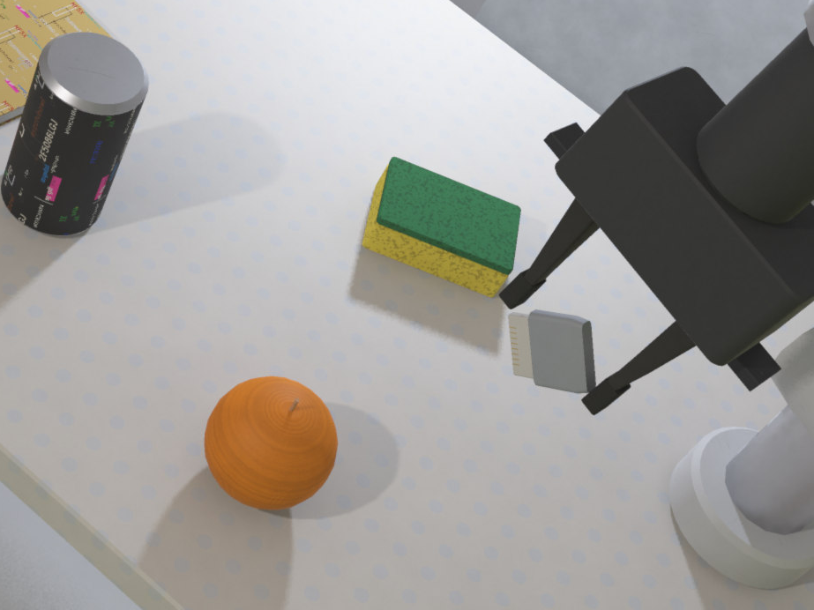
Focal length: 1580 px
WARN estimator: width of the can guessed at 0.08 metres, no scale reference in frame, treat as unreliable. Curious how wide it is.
The span of the can from edge to edge is 0.064 metres.
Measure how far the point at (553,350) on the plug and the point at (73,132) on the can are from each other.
In the real scene, the point at (553,350) on the plug and the point at (73,132) on the can are separated by 0.345 metres, point to point.
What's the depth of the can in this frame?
The camera sees the can at a depth of 0.916 metres.
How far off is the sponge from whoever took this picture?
Along the camera's viewing axis, the sponge is 1.061 metres out.
